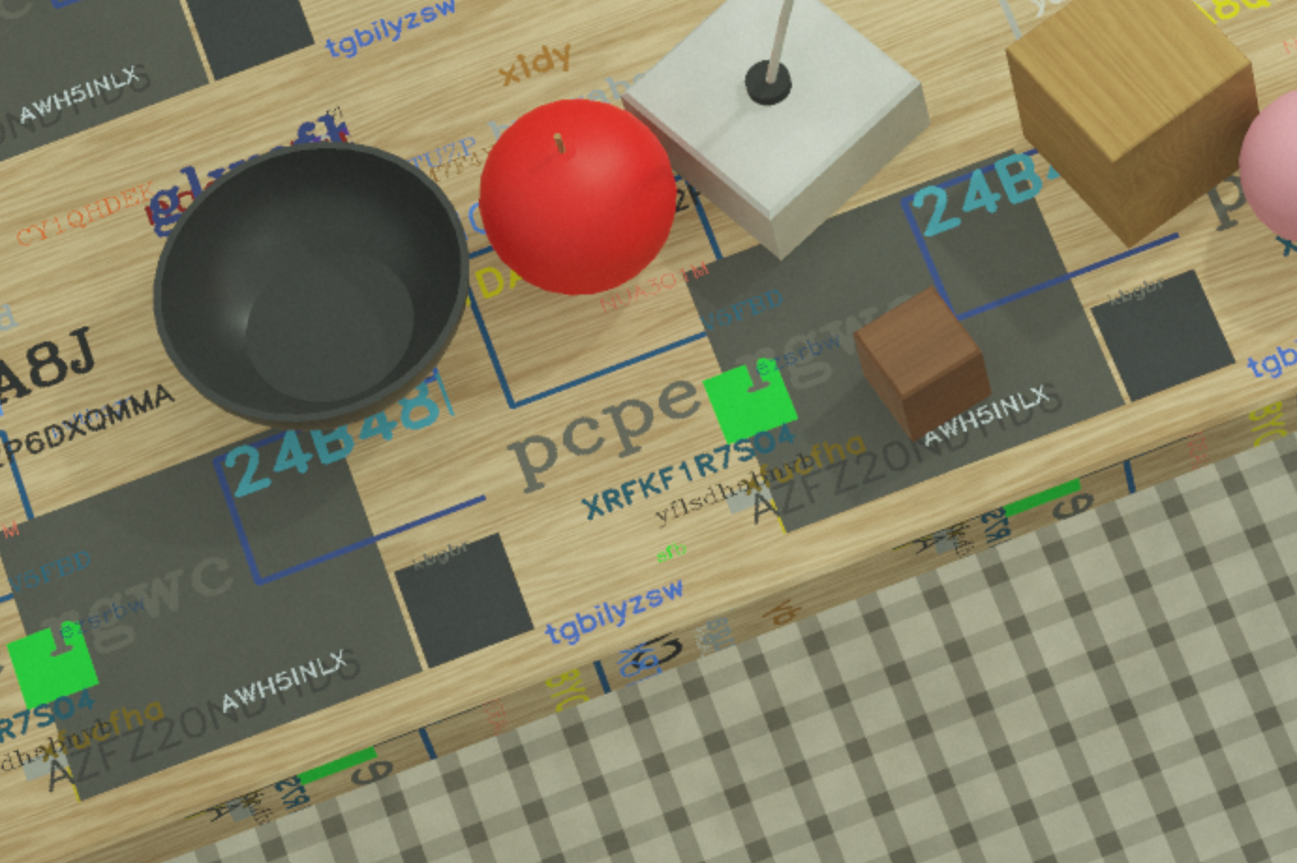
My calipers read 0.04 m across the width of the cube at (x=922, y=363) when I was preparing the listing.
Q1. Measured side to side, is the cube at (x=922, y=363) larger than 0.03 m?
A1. yes

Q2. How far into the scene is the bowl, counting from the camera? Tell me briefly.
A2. The camera depth at the bowl is 2.55 m.

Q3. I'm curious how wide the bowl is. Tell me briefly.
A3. Measured across, the bowl comes to 0.12 m.

